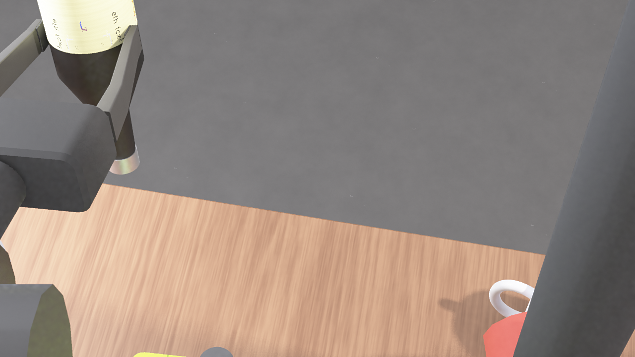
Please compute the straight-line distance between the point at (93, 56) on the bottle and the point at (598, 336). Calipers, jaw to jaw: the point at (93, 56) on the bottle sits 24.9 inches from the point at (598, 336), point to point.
24.9 inches
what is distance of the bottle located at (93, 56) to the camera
47.8 inches
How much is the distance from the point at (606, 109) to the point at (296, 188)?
71.7 inches
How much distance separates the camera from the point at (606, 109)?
28.5 inches
